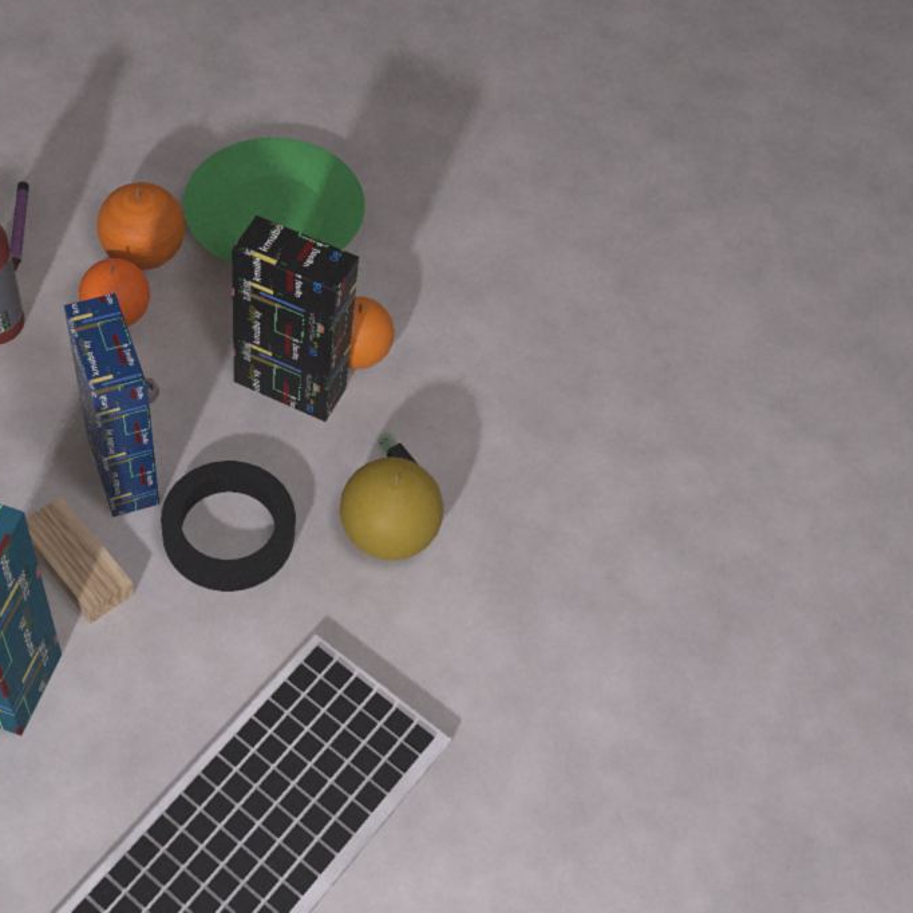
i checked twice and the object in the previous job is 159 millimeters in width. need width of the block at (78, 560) ~44 millimeters
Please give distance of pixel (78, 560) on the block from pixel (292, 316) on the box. ~253 millimeters
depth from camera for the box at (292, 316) ~1088 millimeters
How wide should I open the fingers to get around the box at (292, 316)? ~97 millimeters
